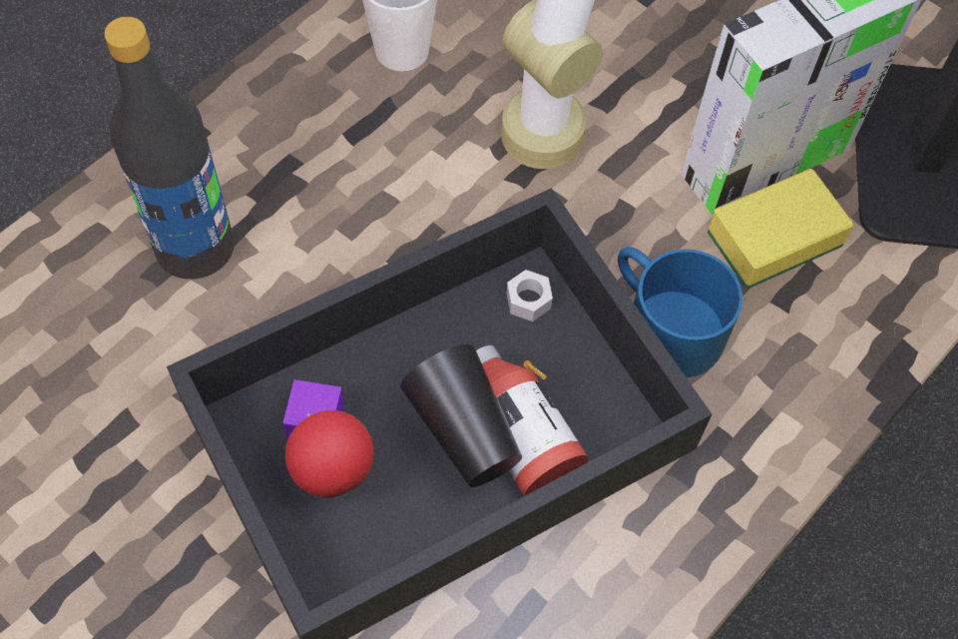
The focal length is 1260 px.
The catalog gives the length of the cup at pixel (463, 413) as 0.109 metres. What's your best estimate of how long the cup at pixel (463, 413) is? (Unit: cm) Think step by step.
Real size = 10.9 cm (as stated)
So the length is 10.9 cm.
